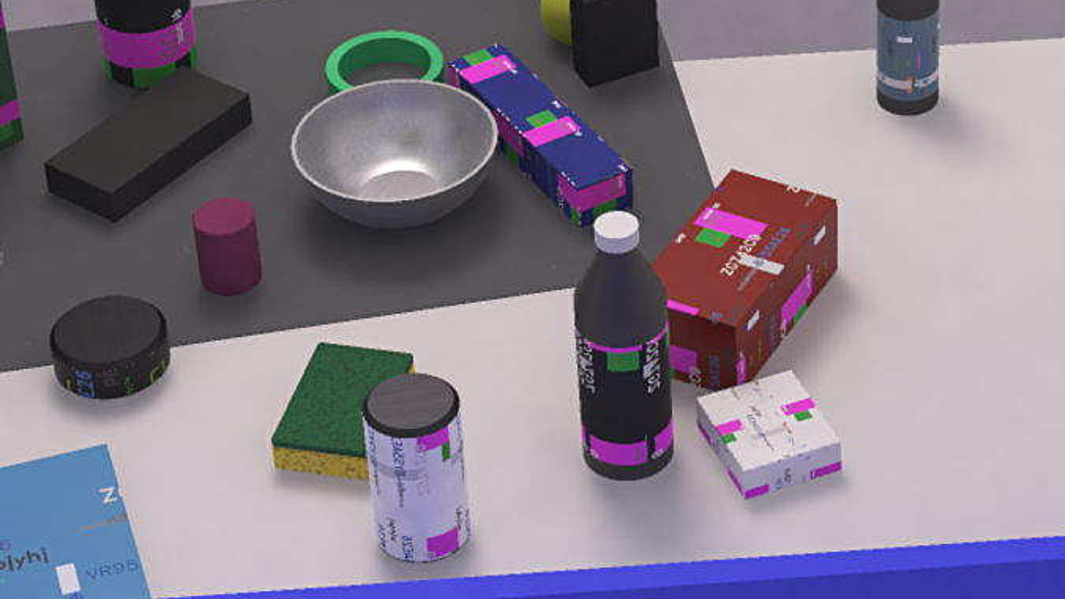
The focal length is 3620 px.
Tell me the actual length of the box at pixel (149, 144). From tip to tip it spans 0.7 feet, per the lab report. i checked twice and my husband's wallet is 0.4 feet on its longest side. 0.7 feet
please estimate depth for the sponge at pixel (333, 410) 11 feet
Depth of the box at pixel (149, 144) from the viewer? 12.1 feet
